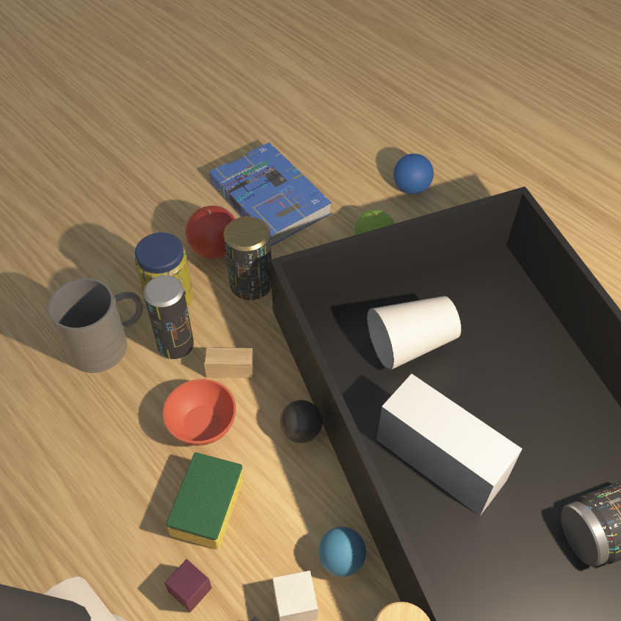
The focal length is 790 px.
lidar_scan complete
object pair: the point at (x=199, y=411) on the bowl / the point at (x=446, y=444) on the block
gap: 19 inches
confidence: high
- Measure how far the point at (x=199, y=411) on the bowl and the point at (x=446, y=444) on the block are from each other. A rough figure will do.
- 19 inches.
